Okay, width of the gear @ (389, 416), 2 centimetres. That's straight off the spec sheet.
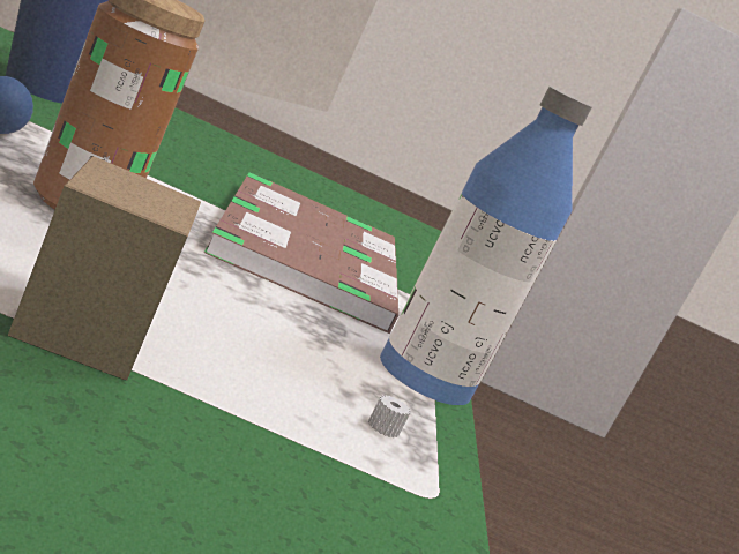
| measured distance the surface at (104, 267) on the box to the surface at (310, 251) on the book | 31 centimetres. |
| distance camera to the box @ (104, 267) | 49 centimetres. |
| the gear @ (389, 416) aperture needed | 2 centimetres. |
